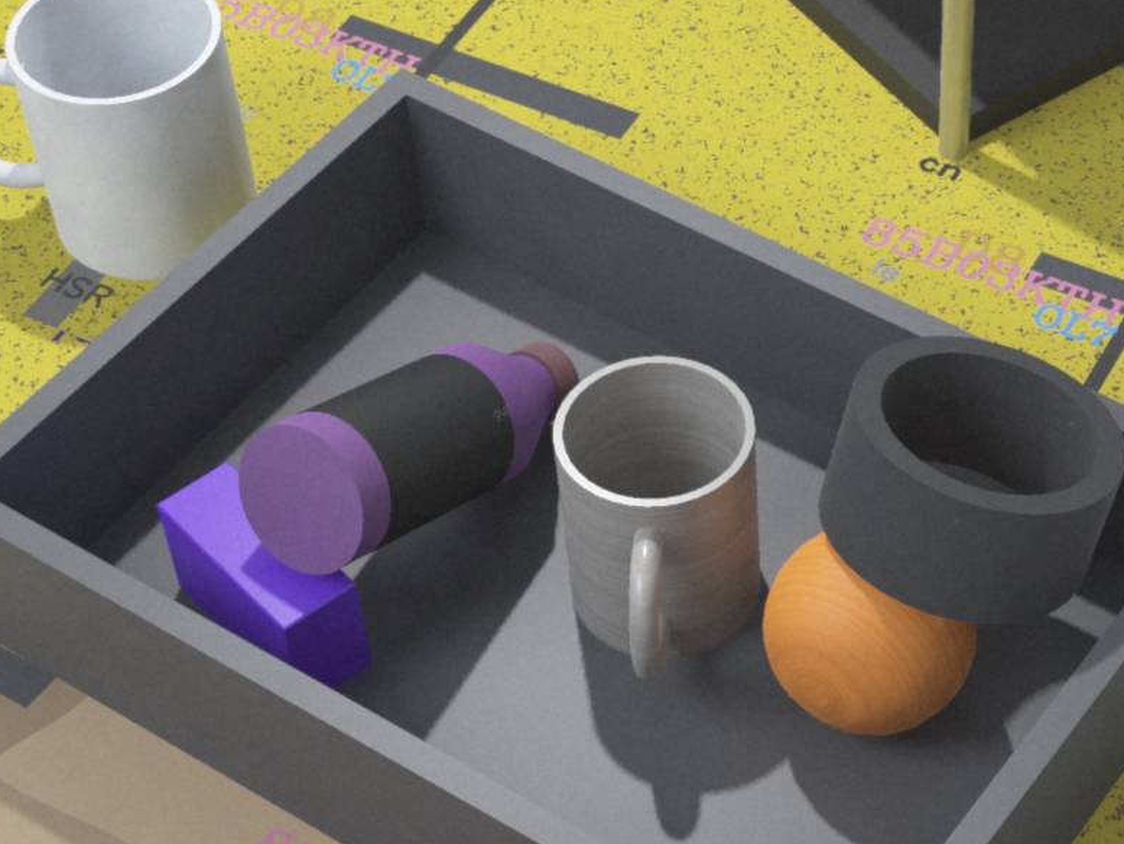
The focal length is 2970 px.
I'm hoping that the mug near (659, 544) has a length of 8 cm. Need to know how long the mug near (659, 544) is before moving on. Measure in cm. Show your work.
Distance from the camera ≈ 104.7 cm
Endpoints: (645, 357), (680, 657)
Size in pixels = sqrt((680 - 645)^2 + (657 - 357)^2) = 302 px
True size = distance from the camera * size in pixels / focal length = 104.7 * 302 / 2970 = 10.6 cm
